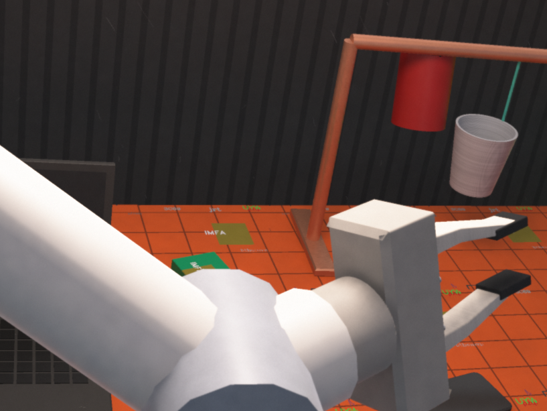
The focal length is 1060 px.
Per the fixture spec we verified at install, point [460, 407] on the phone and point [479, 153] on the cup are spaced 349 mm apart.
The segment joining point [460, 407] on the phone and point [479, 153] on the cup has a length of 349 mm.
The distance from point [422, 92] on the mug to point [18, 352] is 597 mm.
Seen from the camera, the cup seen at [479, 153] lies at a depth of 1359 mm.
